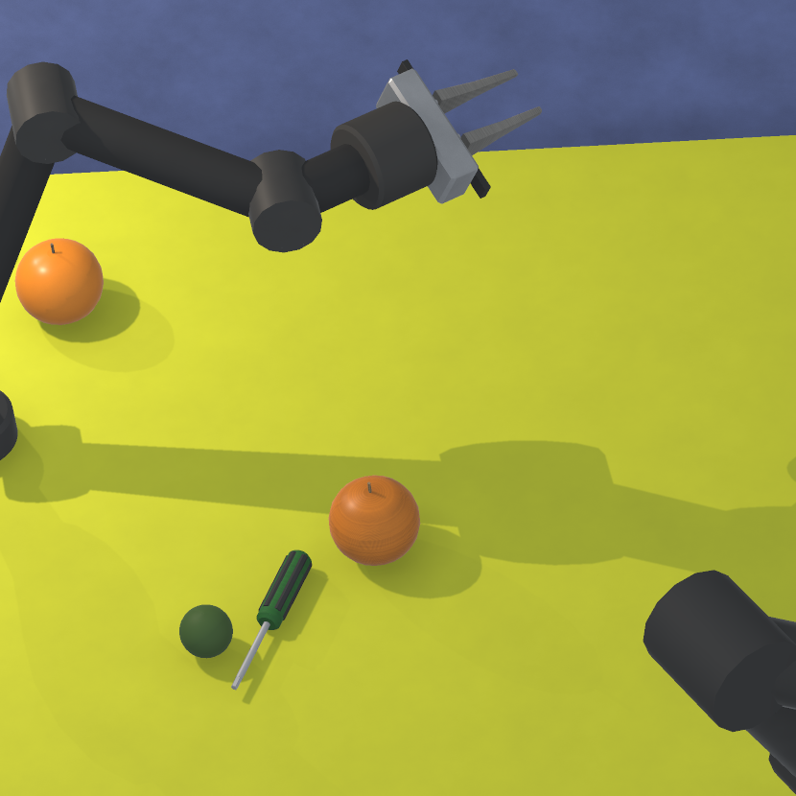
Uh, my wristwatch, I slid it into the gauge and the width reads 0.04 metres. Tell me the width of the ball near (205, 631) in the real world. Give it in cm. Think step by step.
Depth ≈ 417.5 cm
Edges: (179, 631), (232, 631)
Apparent size = 232 - 179 = 53 px
Focal length ≈ 5250 px
Real size = depth * apparent size / focal length = 417.5 * 53 / 5250 = 4.2 cm
